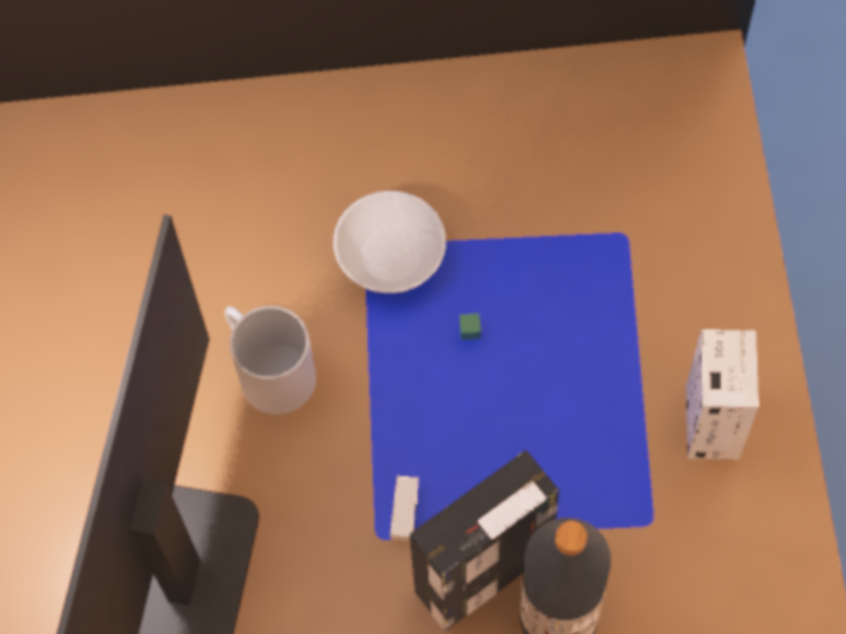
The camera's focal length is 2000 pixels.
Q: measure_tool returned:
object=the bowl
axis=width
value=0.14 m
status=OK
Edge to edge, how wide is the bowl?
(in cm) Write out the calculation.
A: Physical size ~ 14.0 cm, as given
There's nothing to calculate: the width is 14.0 cm.
